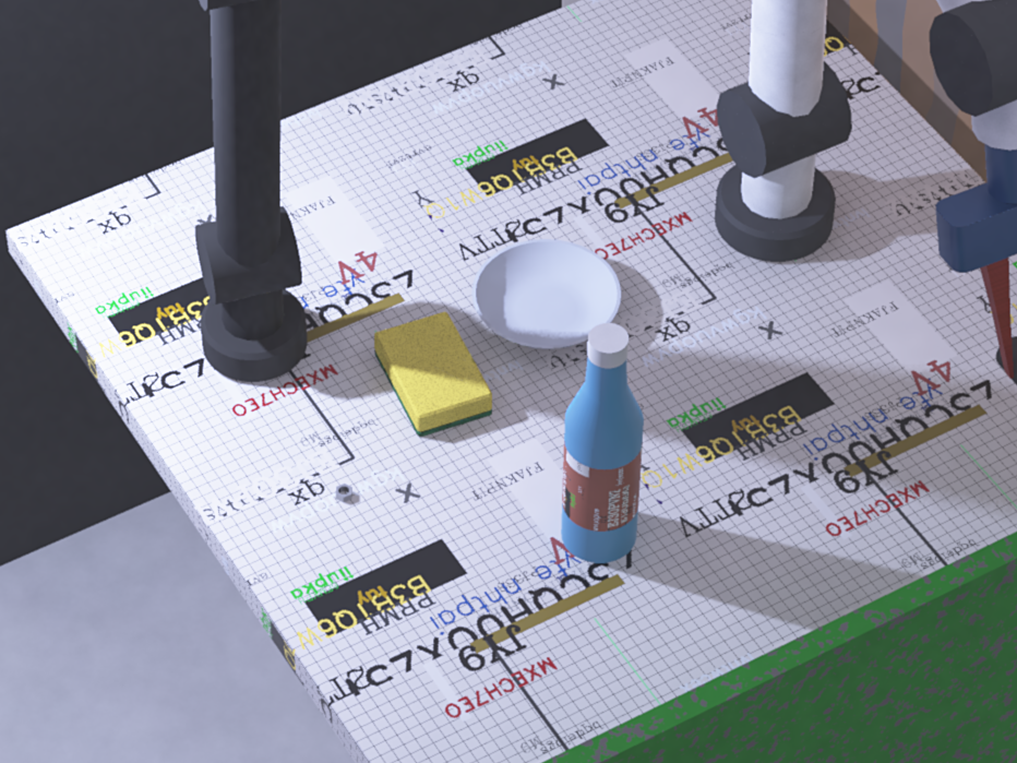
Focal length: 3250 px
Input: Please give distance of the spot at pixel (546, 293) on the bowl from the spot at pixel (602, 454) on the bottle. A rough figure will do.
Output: 32cm
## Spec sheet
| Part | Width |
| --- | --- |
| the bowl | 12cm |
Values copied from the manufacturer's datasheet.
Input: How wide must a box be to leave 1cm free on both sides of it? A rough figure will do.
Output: 14cm
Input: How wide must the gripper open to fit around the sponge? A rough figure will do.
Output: 7cm
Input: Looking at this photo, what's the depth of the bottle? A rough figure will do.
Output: 239cm
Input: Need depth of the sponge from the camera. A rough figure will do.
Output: 258cm
